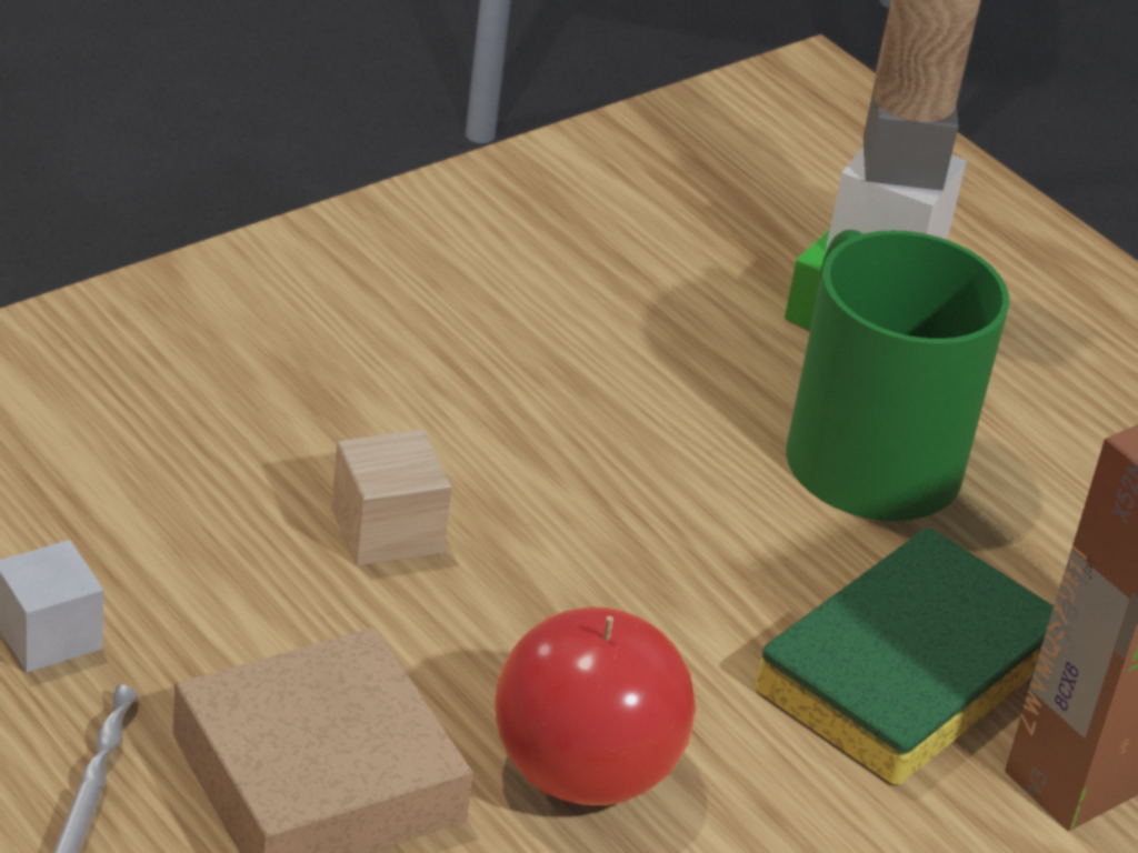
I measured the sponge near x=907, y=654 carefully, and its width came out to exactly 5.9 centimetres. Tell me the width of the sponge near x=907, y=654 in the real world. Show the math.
Actual size = 5.9 cm (as stated)
So the width is 5.9 cm.
